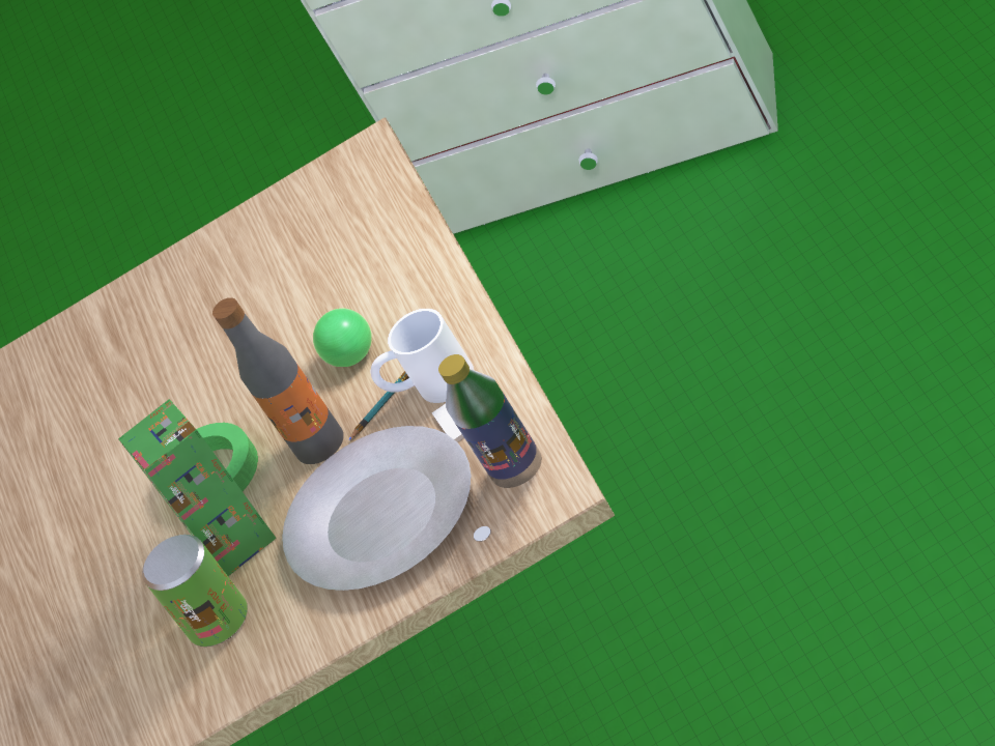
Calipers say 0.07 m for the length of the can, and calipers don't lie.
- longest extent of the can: 0.07 m
